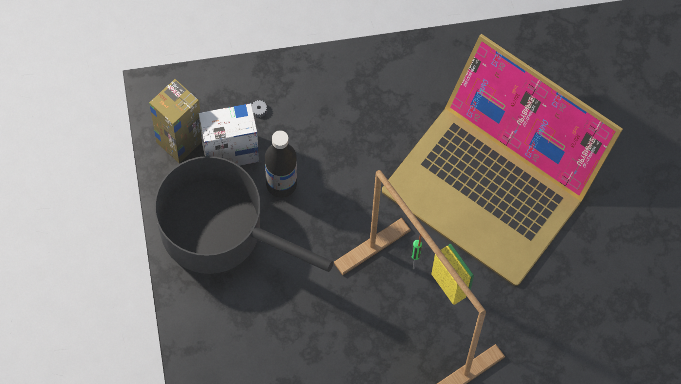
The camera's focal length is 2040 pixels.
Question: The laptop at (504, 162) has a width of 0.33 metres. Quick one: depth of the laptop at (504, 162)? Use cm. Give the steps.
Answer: Real size = 33.0 cm (from the question)
Edges: (437, 118), (574, 211)
Size in pixels = √((574 − 437)² + (211 − 118)²) = 166 px
Distance = focal length × real size ÷ size in pixels = 2040 × 33.0 ÷ 166 = 405.5 cm
